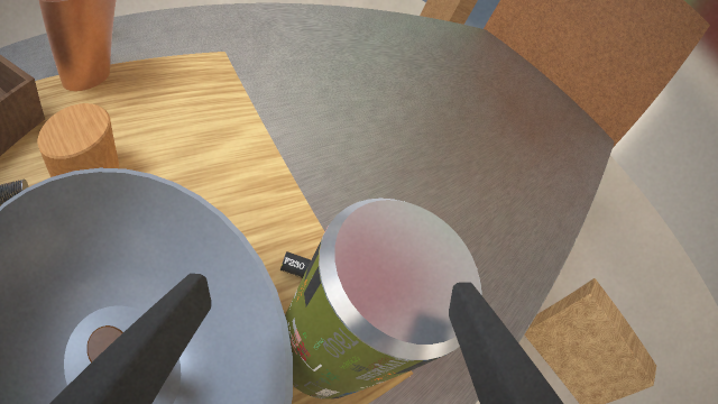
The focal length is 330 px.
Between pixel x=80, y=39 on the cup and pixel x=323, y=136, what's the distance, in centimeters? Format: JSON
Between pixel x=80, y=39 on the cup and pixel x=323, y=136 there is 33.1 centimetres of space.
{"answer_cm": 33.1}

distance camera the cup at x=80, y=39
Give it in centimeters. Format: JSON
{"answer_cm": 25.1}

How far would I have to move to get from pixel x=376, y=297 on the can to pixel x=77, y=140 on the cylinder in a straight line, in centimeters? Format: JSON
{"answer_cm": 27}

